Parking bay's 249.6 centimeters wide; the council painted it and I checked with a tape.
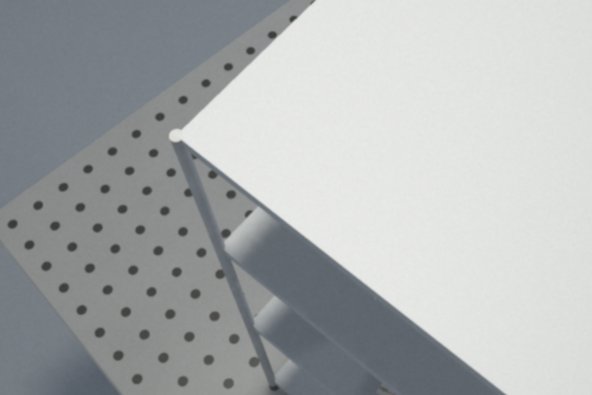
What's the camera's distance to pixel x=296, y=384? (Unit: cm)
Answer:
About 110.9 centimeters
